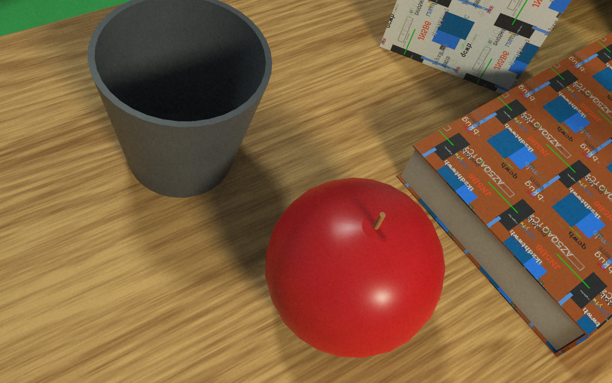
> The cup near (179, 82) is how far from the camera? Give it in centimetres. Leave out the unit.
34.7
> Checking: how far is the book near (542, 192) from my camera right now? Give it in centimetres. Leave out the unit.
34.4
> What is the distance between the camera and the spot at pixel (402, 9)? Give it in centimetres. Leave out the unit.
39.7
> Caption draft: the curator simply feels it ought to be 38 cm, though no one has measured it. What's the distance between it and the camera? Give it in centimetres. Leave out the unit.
39.7
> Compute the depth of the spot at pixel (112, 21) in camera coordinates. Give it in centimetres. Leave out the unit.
29.4
